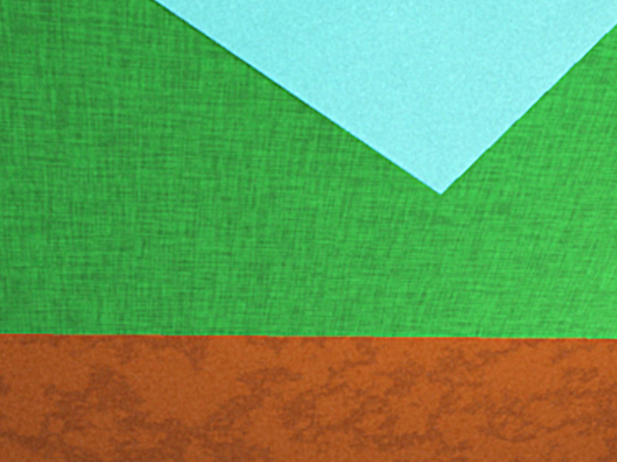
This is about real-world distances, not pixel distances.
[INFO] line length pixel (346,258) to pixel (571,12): 19 centimeters
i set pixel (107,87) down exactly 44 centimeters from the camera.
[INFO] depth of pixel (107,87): 44 centimeters
